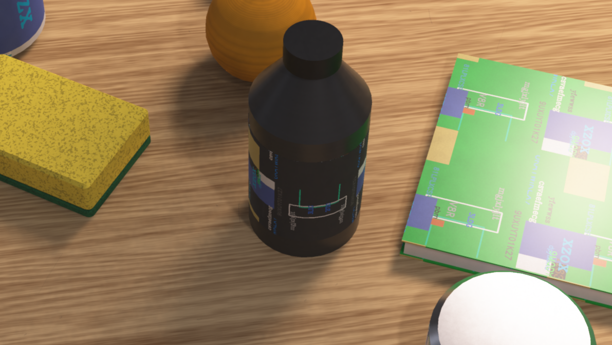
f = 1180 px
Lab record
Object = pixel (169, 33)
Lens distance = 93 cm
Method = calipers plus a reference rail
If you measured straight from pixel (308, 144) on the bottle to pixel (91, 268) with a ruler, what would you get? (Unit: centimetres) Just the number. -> 18
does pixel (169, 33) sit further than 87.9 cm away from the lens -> Yep.
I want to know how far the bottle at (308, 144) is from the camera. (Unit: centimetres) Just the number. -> 70.5
